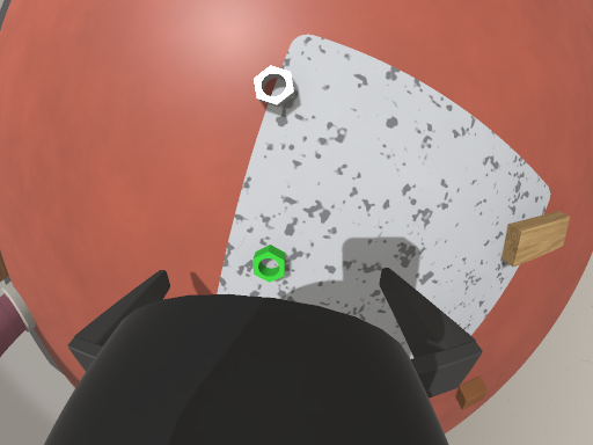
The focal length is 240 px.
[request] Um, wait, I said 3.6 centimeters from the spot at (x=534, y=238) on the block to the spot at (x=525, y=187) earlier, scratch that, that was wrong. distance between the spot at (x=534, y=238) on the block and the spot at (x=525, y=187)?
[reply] 3.5 centimeters
